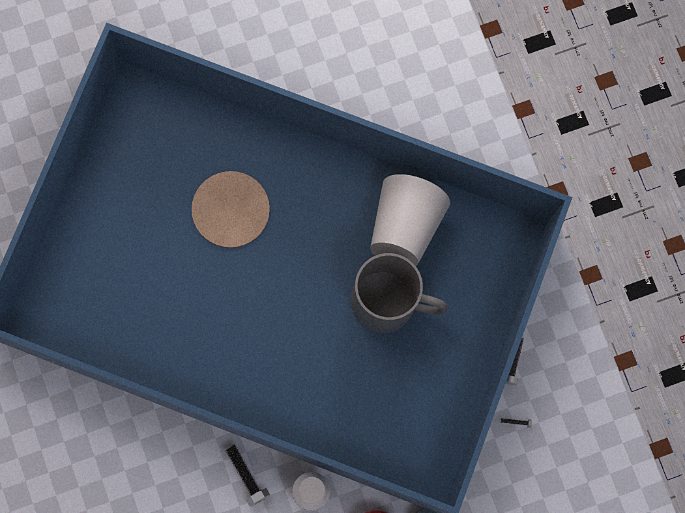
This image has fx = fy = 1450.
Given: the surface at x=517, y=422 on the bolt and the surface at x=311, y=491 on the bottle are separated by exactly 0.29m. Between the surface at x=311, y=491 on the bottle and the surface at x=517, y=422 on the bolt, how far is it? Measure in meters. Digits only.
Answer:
0.29
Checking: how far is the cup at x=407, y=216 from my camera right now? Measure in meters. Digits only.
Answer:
1.75
